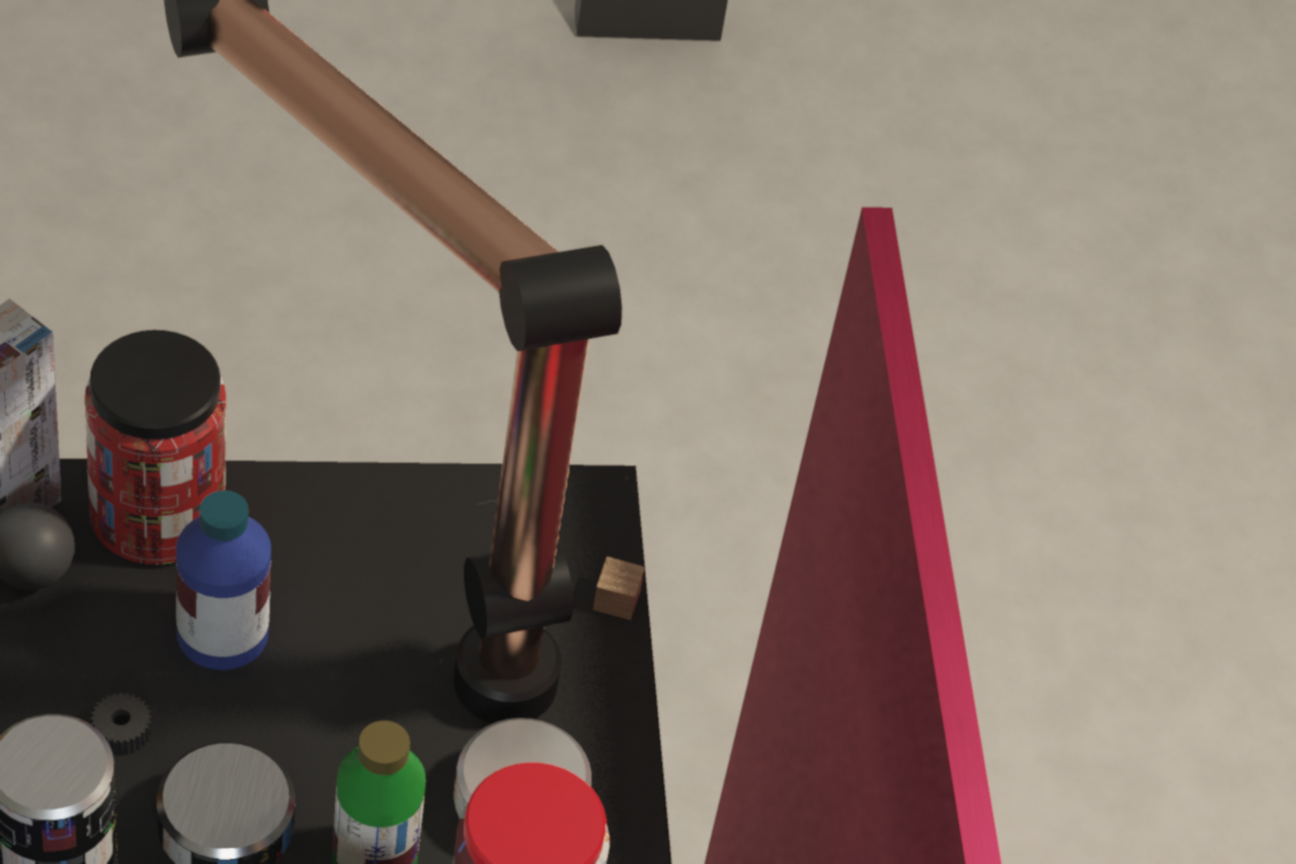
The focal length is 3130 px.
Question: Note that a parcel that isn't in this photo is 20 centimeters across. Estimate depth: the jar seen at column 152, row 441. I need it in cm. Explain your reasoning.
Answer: Actual size ≈ 8.7 cm
Opposite edges: (87, 447), (225, 447)
Apparent size = 225 − 87 = 138 px
Distance = focal length × actual size / apparent size = 3130 × 8.7 / 138 = 197.3 cm
